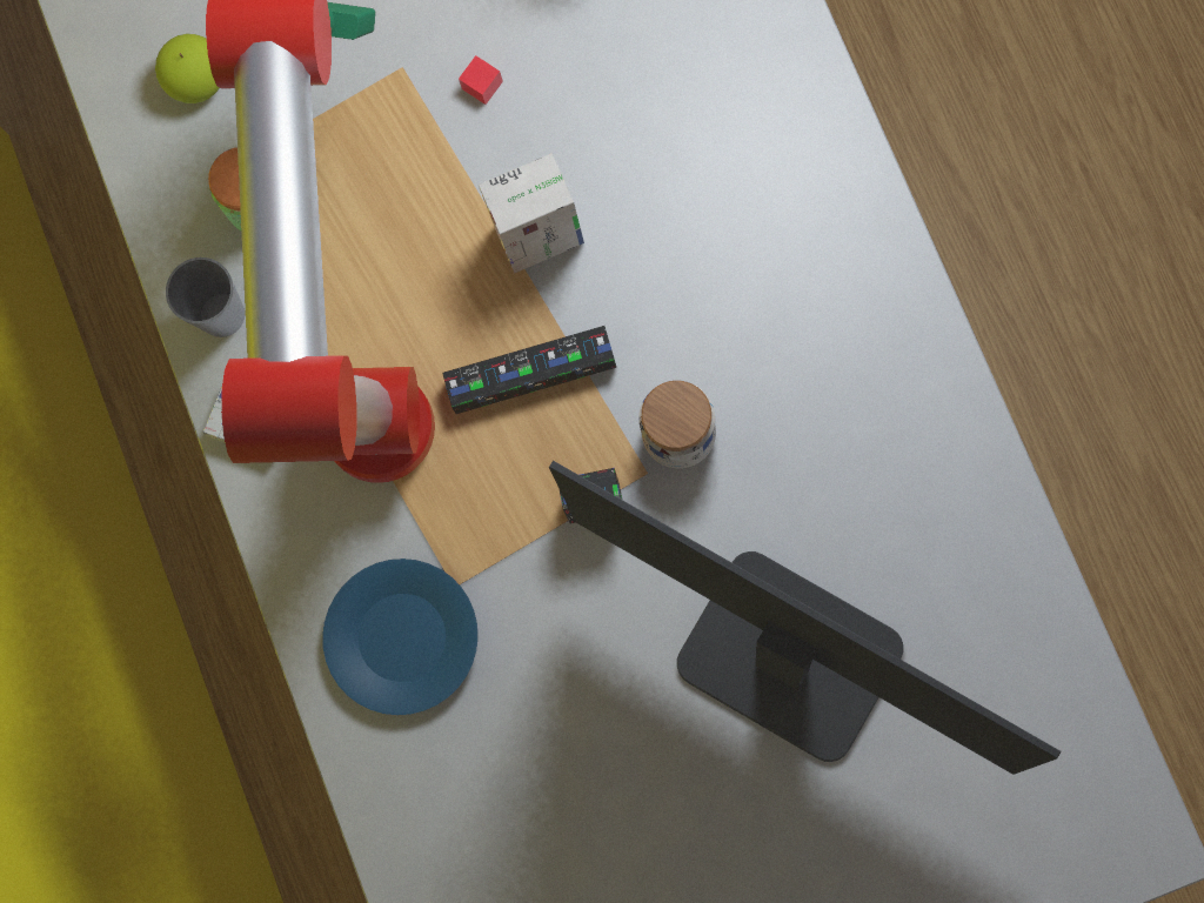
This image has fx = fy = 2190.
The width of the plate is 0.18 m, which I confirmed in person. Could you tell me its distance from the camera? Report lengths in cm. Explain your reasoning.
Real size = 18.0 cm, as given
Endpoints: (345, 691), (455, 581)
Apparent size = sqrt((455 - 345)**2 + (691 - 581)**2) = 156 px
Depth = focal length * real size / apparent size = 2190 * 18.0 / 156 = 252.7 cm
